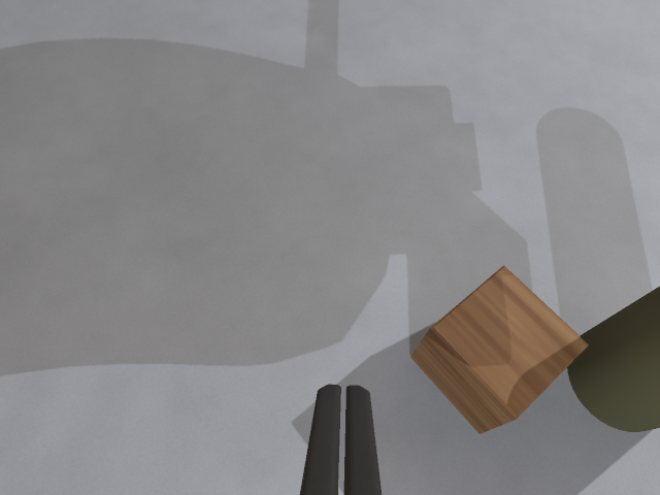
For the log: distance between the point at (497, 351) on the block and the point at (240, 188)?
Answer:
13.2 centimetres
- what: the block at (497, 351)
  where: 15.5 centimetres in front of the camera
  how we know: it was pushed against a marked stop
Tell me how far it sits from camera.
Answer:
15.5 centimetres
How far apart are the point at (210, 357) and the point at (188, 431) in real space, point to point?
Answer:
2.7 centimetres
